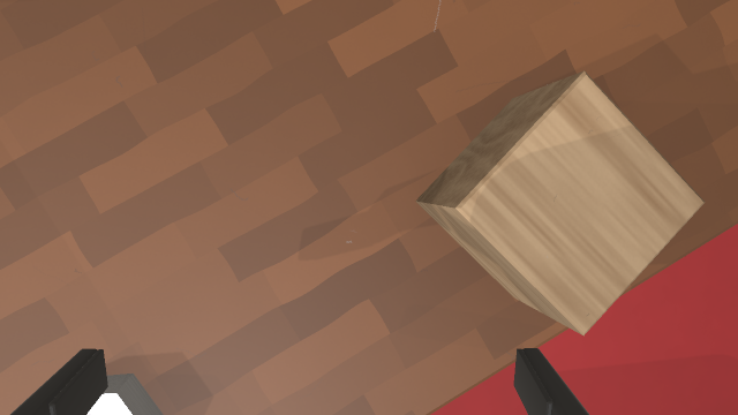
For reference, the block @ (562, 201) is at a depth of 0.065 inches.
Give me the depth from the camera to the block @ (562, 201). 0.065 inches can't be right. It looks like about 5.6 inches.
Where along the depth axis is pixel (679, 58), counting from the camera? Close to 7.8 inches.
